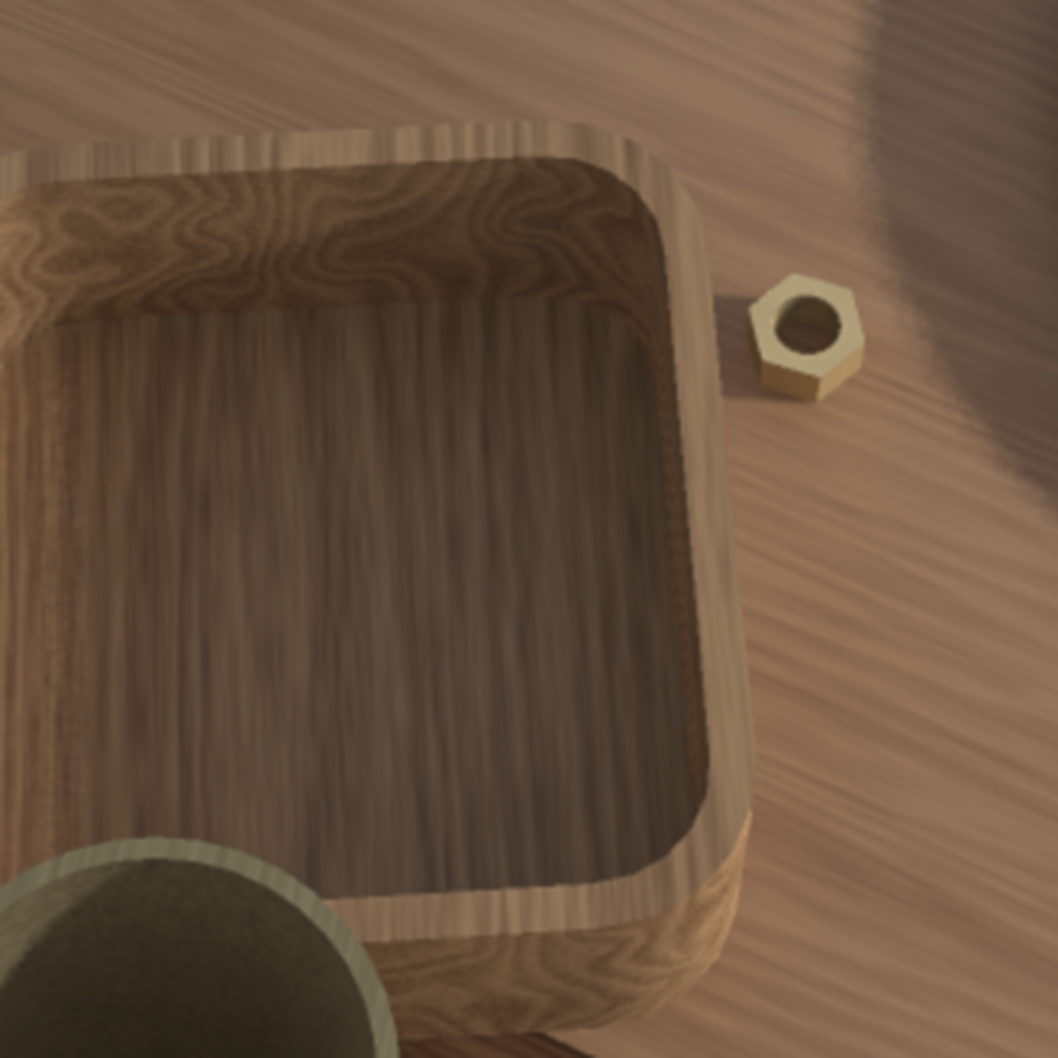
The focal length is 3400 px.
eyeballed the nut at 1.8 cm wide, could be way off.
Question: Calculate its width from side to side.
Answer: Roughly 2.2 cm

